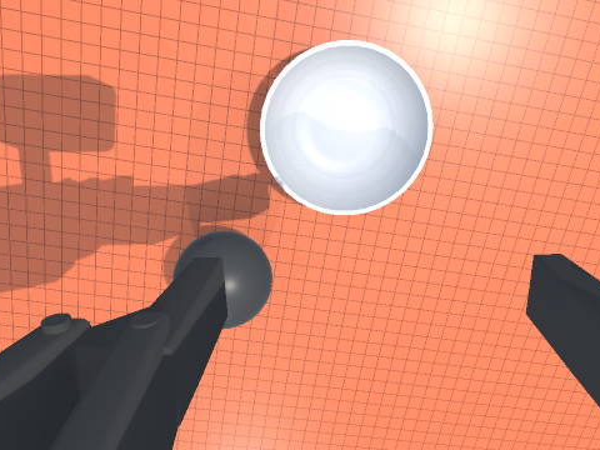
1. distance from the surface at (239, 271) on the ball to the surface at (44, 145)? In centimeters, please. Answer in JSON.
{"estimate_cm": 16.2}
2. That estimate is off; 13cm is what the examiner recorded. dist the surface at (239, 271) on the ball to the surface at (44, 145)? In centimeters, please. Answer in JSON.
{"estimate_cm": 13}
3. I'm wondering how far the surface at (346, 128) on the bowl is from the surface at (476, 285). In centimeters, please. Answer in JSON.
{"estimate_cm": 13.2}
